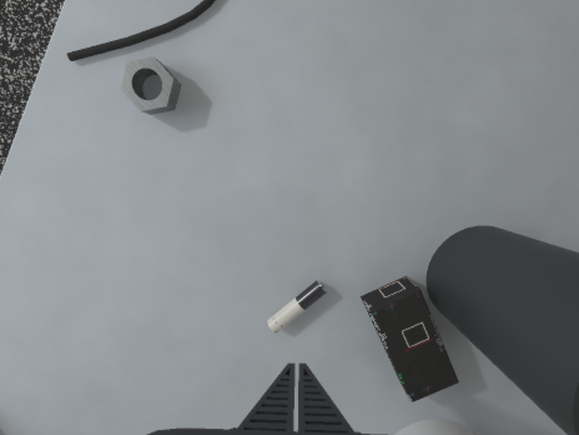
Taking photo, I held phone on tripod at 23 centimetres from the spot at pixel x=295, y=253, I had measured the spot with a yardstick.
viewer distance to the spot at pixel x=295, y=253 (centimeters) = 23
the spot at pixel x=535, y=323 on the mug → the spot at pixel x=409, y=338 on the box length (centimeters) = 9
